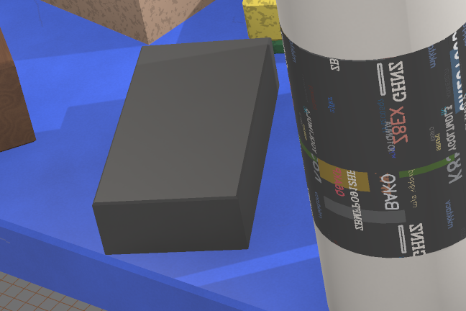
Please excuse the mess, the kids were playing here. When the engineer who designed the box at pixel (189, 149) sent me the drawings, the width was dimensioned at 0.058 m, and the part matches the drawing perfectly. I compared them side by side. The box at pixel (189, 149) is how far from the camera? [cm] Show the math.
Physical size ~ 5.8 cm, as given
Endpoints: (115, 132), (264, 160)
Size in pixels = sqrt((264 - 115)**2 + (160 - 132)**2) = 152 px
Focal length ~ 1680 px
Depth = focal length * physical size / size in pixels = 1680 * 5.8 / 152 = 64.1 cm
